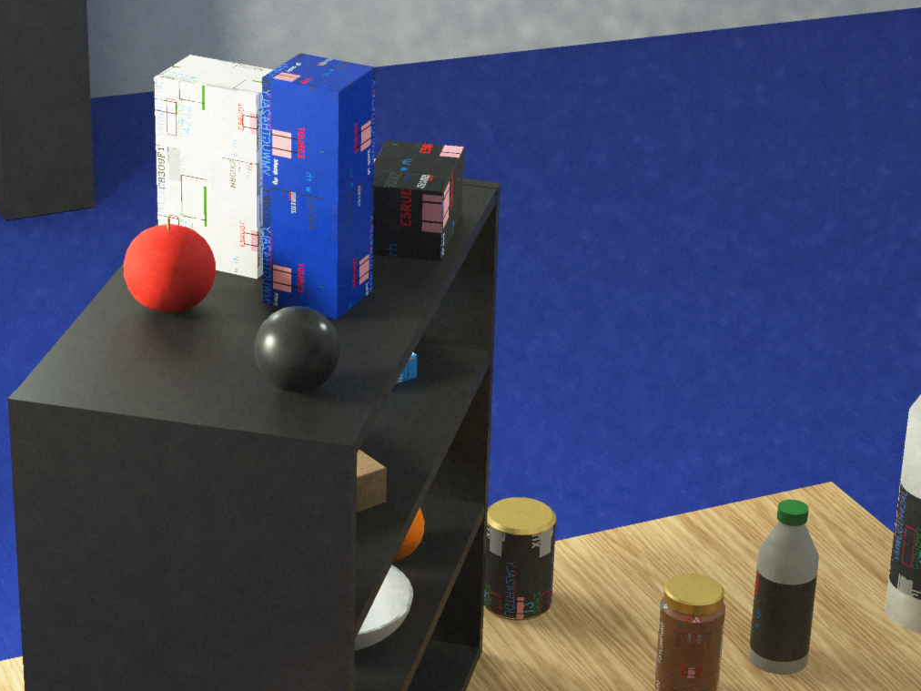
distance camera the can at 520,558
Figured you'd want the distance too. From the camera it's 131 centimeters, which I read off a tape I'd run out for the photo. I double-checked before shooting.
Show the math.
Distance from the camera ≈ 131.0 cm (given)
So the depth is 131.0 cm.
